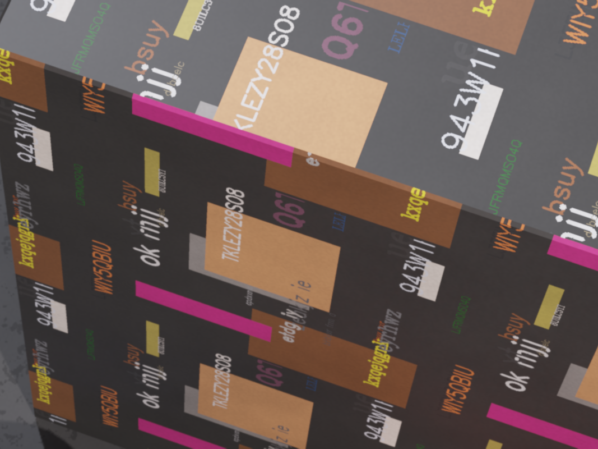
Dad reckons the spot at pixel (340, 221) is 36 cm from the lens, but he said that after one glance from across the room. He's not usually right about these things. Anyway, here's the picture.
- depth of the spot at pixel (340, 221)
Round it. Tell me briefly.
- That's 45 cm.
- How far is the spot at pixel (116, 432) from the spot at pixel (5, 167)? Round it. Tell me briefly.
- Looks like 14 cm.
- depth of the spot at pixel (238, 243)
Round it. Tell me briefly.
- 47 cm.
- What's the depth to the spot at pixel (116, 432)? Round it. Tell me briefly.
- Estimated at 60 cm.
